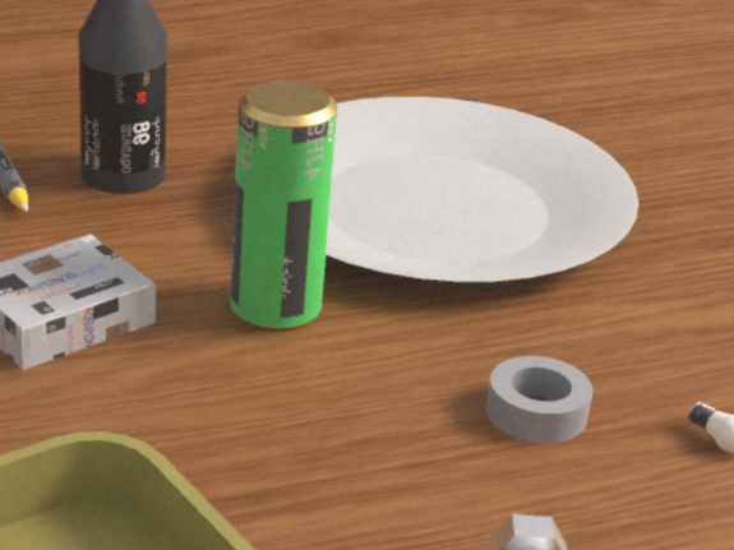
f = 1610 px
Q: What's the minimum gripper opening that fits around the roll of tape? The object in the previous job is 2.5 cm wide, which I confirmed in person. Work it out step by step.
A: Distance ≈ 83.9 cm
Opposite edges: (489, 391), (589, 407)
Apparent span = sqrt((589 - 489)^2 + (407 - 391)^2) = 101 px
Actual span = distance * apparent span / focal length = 83.9 * 101 / 1610 = 5.3 cm
